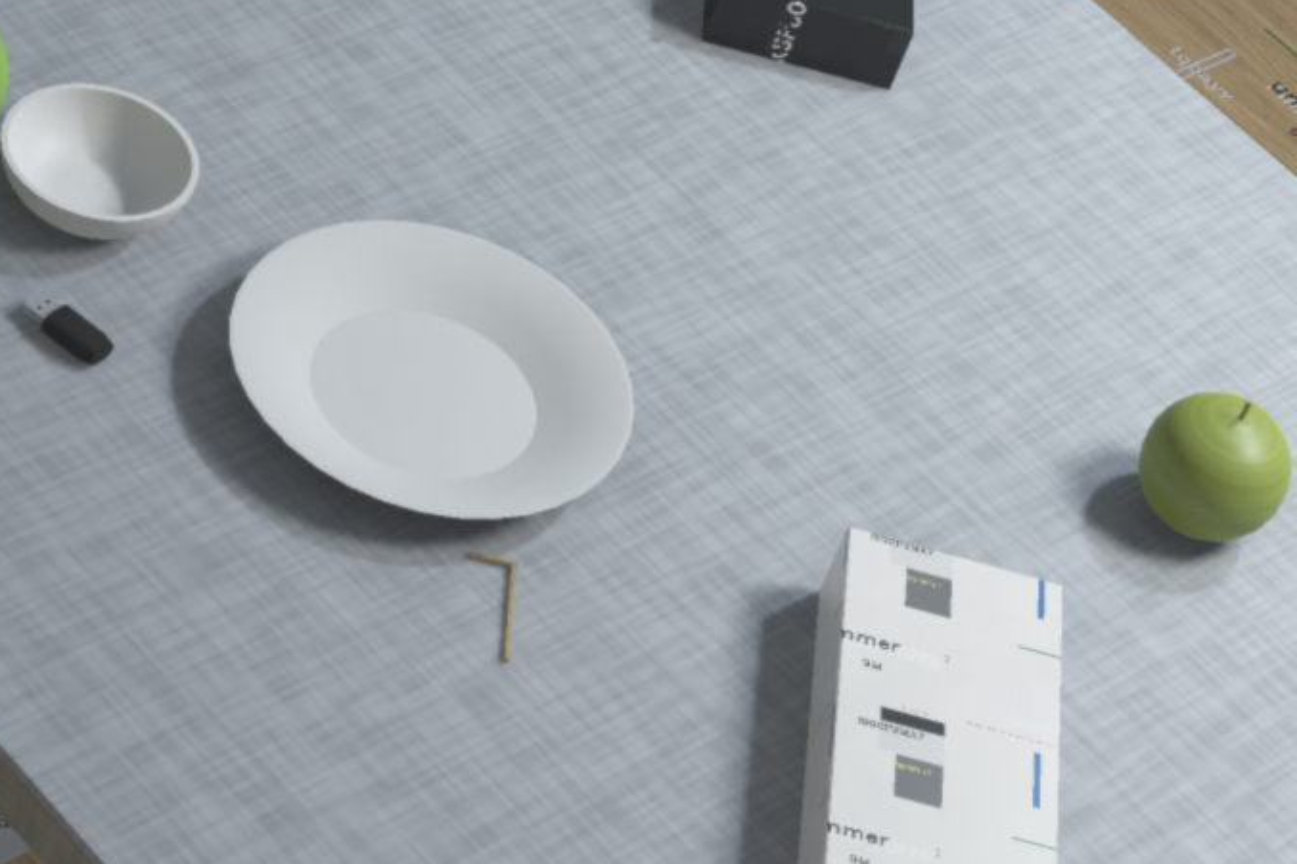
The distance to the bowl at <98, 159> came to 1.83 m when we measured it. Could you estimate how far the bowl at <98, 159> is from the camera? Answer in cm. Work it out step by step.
Depth = 183.0 cm (from the question)
No estimate is needed, so the answer is 183.0 cm.
